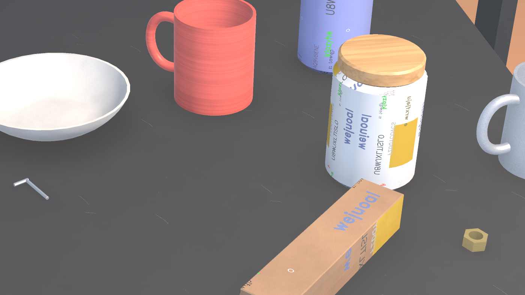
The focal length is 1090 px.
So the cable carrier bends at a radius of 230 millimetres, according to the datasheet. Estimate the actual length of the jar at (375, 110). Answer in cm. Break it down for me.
Depth ≈ 98.0 cm
Opposite edges: (370, 181), (383, 35)
Size in pixels = sqrt((383 - 370)^2 + (181 - 35)^2) = 147 px
Actual size = depth * size in pixels / focal length = 98.0 * 147 / 1090 = 13.2 cm
